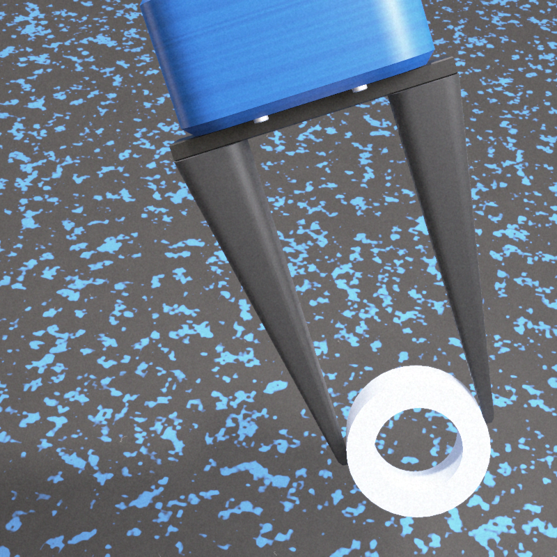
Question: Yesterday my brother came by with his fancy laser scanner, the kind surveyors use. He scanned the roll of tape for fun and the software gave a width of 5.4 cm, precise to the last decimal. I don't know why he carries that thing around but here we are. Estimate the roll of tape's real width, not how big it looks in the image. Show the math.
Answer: Real size = 5.4 cm (your figure)
So the width is 5.4 cm.
